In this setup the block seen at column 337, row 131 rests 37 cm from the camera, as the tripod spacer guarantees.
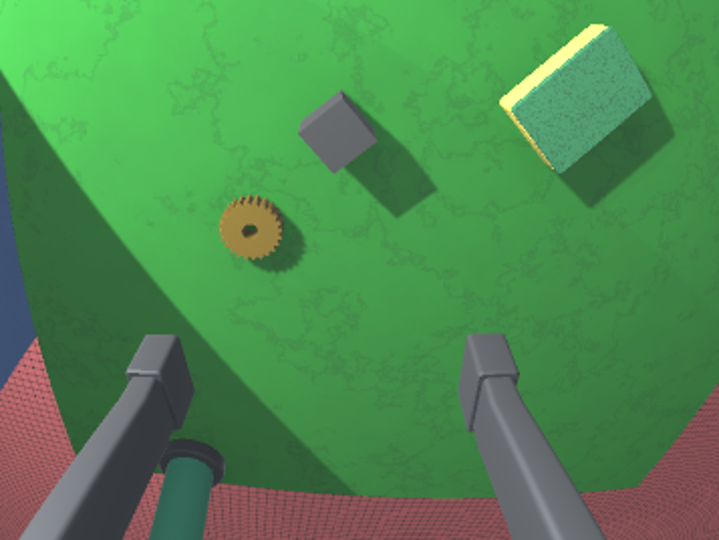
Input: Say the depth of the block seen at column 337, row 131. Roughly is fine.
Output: 37 cm
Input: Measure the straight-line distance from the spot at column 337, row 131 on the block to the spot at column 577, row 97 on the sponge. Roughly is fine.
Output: about 21 cm
